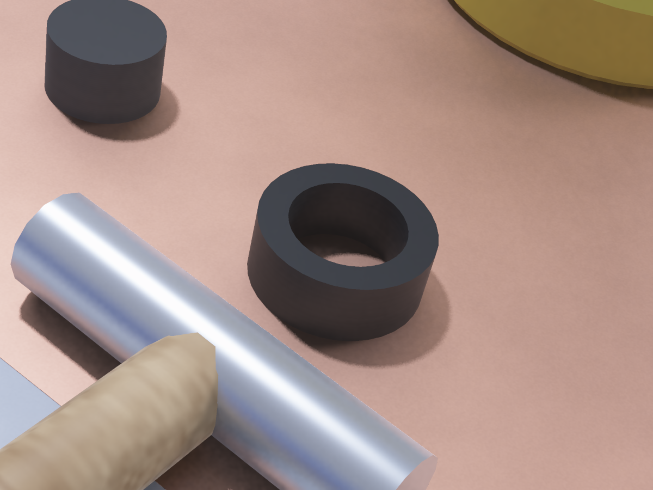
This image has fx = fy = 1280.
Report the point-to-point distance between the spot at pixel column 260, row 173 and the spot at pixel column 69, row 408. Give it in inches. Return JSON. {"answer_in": 4.8}
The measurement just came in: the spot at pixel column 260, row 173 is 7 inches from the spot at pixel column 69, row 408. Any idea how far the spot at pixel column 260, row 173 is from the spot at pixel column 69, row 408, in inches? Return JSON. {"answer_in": 7}
